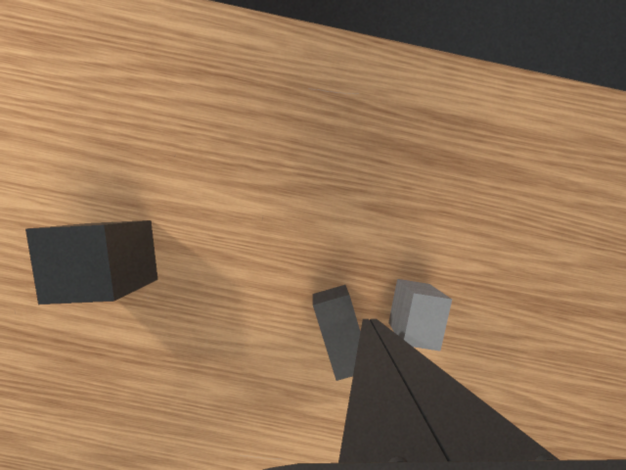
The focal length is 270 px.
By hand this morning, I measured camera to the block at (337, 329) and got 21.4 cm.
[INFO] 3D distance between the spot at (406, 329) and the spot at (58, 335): 30.4 cm.
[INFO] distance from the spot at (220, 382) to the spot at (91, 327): 12.6 cm.
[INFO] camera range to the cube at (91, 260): 18.1 cm.
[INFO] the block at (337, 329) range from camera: 21.4 cm.
